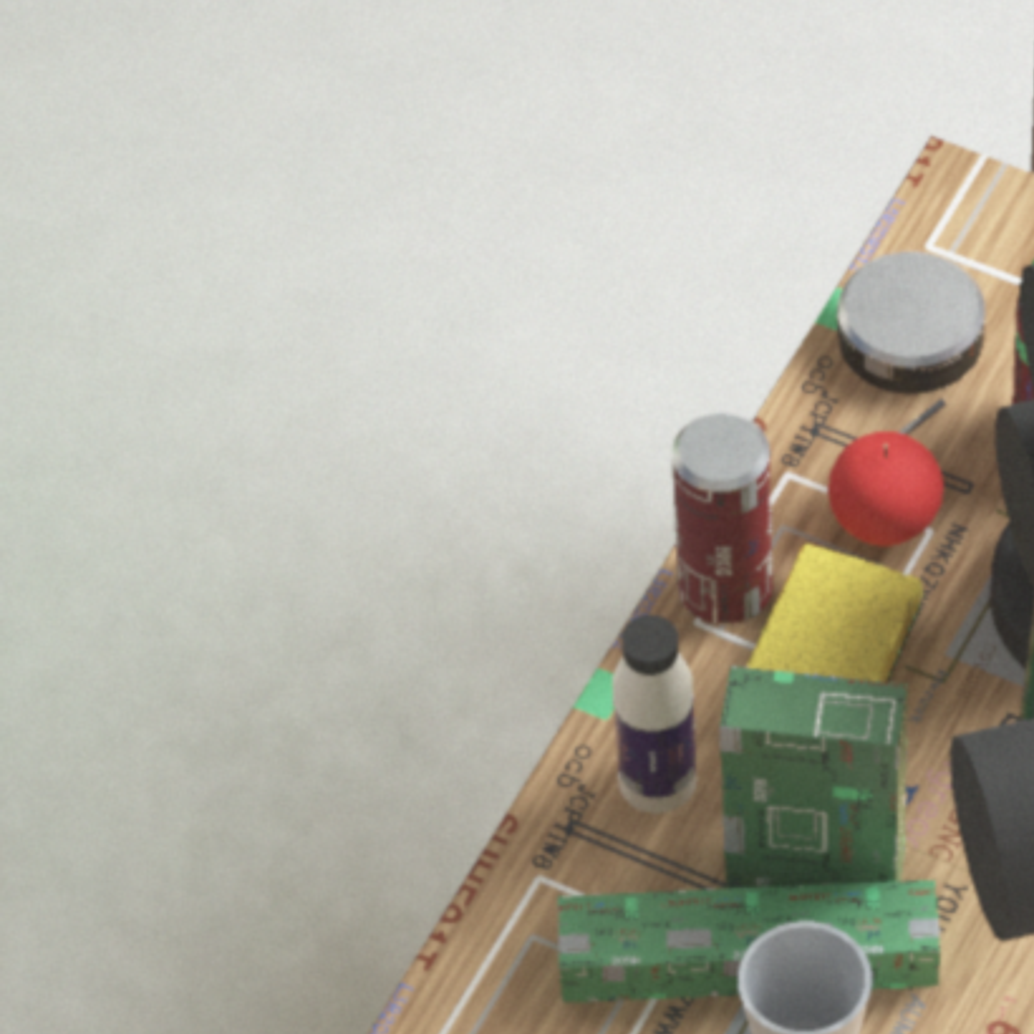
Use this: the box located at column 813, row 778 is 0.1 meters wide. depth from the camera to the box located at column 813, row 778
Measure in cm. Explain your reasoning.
Real span = 10.0 cm (as stated)
Edges: (722, 776), (904, 776)
Apparent span = 904 - 722 = 182 px
Focal length ~ 5070 px
Distance = focal length * real span / apparent span = 5070 * 10.0 / 182 = 278.6 cm
